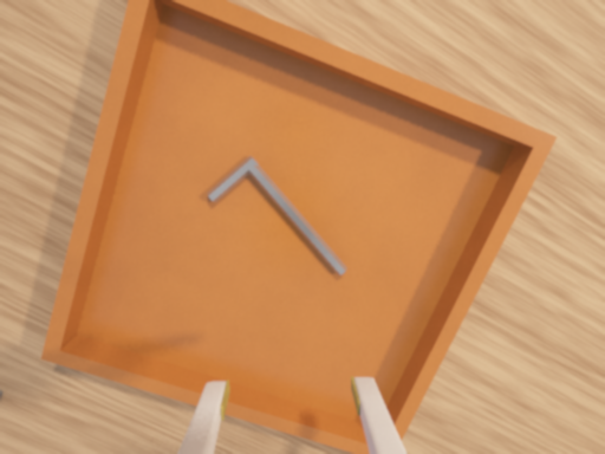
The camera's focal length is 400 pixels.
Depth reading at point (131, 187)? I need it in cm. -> approximately 18.5 cm
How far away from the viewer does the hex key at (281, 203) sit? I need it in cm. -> approximately 18.3 cm
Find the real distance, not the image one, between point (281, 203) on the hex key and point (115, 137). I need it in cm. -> approximately 7.6 cm
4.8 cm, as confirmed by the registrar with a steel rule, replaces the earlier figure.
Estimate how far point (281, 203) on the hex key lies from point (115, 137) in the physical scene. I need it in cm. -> 4.8 cm
